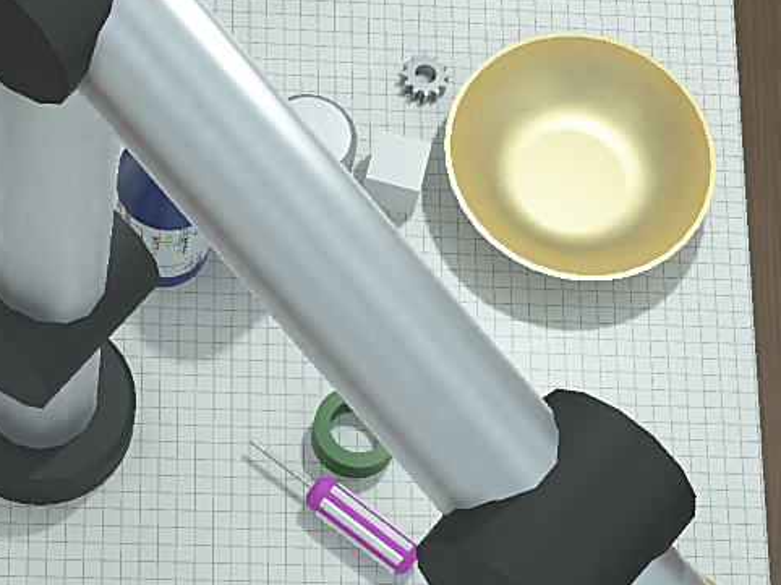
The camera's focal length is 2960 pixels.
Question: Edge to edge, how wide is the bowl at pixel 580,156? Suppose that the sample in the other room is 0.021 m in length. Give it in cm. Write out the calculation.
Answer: Depth ≈ 173.6 cm
Edge pixels: (446, 156), (713, 156)
Apparent span = 713 − 446 = 267 px
True span = depth × apparent span / focal length = 173.6 × 267 / 2960 = 15.7 cm
